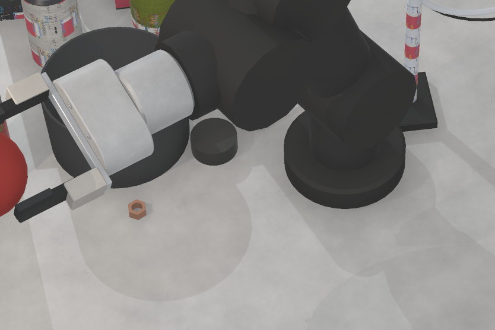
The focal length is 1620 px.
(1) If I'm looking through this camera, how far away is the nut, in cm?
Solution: 185
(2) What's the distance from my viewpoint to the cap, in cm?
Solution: 189
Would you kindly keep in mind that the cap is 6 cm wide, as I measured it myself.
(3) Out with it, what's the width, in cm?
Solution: 6
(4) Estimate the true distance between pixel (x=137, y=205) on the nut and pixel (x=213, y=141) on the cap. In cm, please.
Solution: 13
